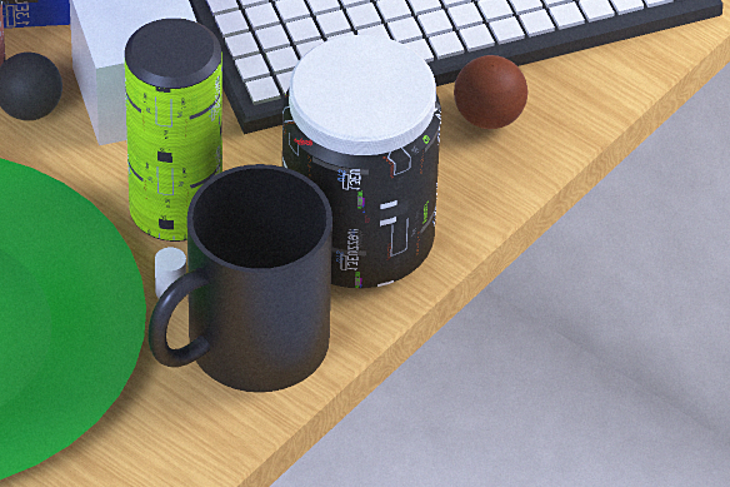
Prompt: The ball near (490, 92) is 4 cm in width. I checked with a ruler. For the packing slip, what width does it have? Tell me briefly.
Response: The physical width of the ball near (490, 92) comes out to 4 cm.

